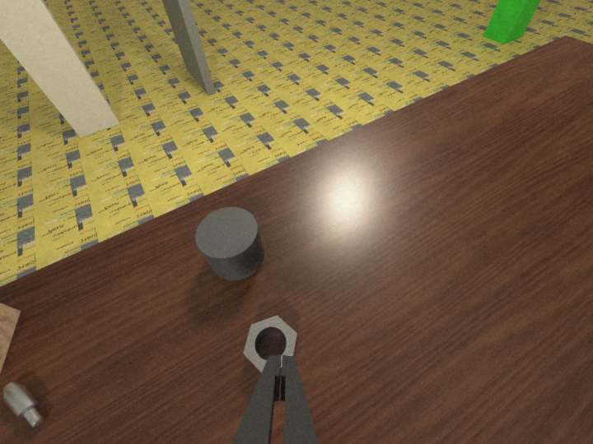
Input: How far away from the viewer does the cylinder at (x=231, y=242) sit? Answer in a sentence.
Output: Relative to the camera, the cylinder at (x=231, y=242) sits at a depth of 204 mm.
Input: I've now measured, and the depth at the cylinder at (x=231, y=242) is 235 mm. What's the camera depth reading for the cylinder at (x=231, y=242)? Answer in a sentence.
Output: The distance between the lens and the cylinder at (x=231, y=242) is 235 mm.
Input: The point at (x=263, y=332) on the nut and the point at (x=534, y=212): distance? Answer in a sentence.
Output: From the point at (x=263, y=332) on the nut to the point at (x=534, y=212) it is 303 mm.
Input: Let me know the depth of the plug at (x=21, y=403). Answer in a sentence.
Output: The distance between the lens and the plug at (x=21, y=403) is 200 mm.
